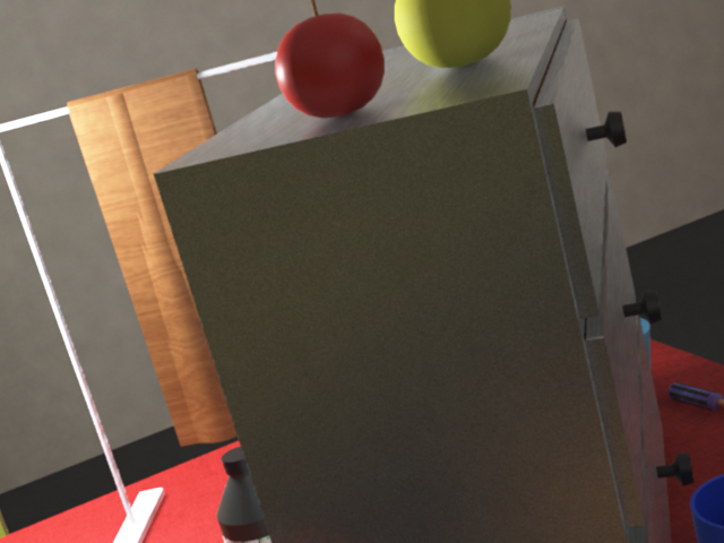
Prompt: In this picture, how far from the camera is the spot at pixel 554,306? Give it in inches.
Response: 25.7 in

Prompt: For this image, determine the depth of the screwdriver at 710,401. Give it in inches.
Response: 45.6 in

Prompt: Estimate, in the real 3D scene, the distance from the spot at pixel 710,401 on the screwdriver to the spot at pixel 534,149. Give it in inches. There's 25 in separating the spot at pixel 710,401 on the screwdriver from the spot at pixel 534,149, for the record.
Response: 25 in

